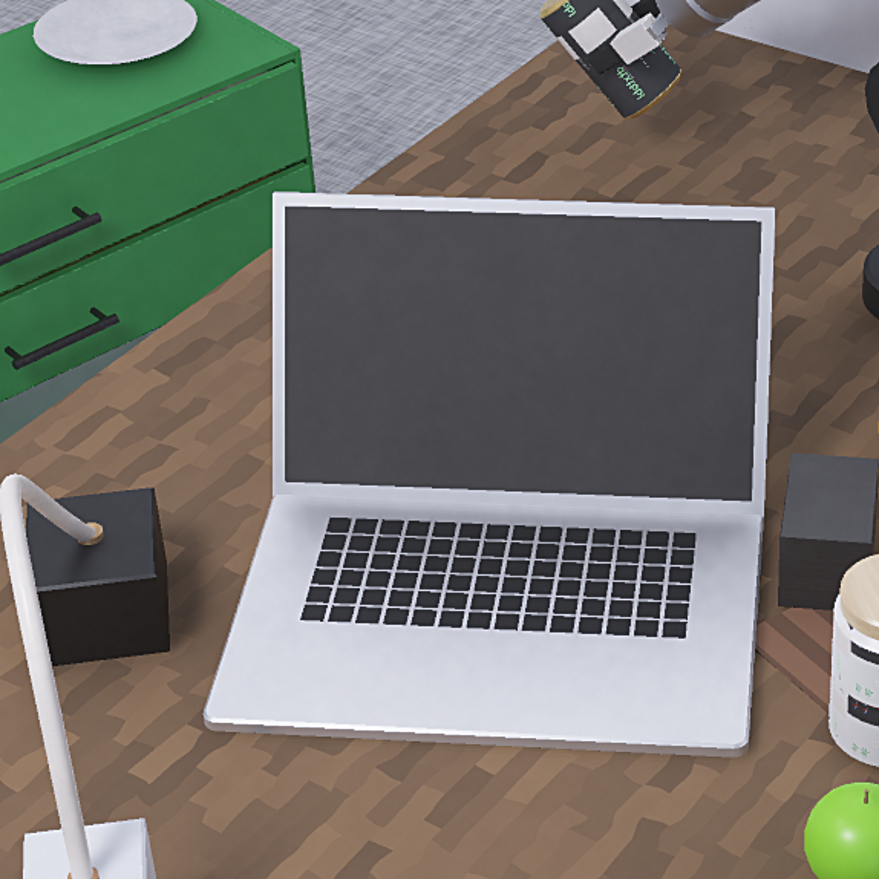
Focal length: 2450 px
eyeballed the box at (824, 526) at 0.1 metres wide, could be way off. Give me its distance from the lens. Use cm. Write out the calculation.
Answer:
True size ~ 6.2 cm
Opposite edges: (782, 529), (873, 535)
Apparent size = sqrt((873 - 782)**2 + (535 - 529)**2) = 91 px
Depth = focal length * true size / apparent size = 2450 * 6.2 / 91 = 166.9 cm
